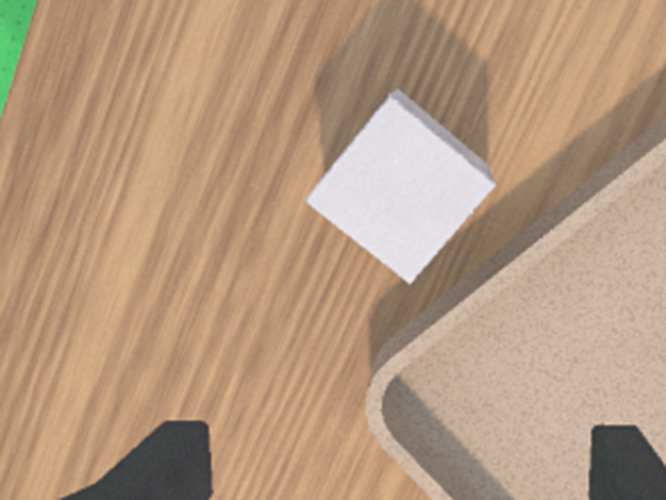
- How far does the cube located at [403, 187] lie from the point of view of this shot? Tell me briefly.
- 0.317 metres from the camera.
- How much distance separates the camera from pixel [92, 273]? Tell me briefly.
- I'd say 0.41 metres.
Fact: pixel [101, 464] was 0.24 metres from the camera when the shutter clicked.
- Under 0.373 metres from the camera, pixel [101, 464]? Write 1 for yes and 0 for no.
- 1
